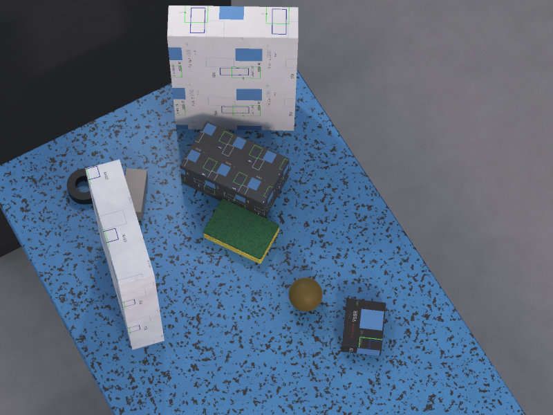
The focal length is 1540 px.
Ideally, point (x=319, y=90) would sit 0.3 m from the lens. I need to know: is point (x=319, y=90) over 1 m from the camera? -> yes
